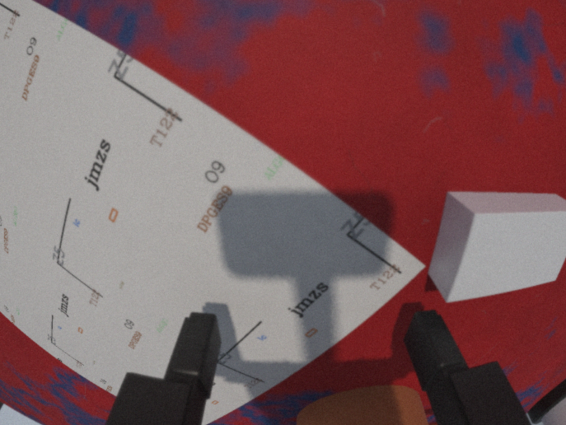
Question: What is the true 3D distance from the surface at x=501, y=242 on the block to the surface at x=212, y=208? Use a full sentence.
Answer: From the surface at x=501, y=242 on the block to the surface at x=212, y=208 it is 0.093 meters.

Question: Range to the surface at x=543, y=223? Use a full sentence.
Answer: The distance between the lens and the surface at x=543, y=223 is 0.067 meters.

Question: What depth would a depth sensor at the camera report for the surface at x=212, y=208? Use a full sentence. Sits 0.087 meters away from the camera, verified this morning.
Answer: Measured from the camera, the surface at x=212, y=208 is 0.087 meters away.

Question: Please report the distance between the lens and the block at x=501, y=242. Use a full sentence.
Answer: Along the camera's viewing axis, the block at x=501, y=242 is 0.07 meters out.

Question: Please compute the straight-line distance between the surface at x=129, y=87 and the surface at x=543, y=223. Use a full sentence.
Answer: The vector from the surface at x=129, y=87 to the surface at x=543, y=223 has a length of 0.141 meters.

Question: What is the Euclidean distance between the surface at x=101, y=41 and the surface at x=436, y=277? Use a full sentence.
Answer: The 3D distance between the surface at x=101, y=41 and the surface at x=436, y=277 comes to 0.137 meters.

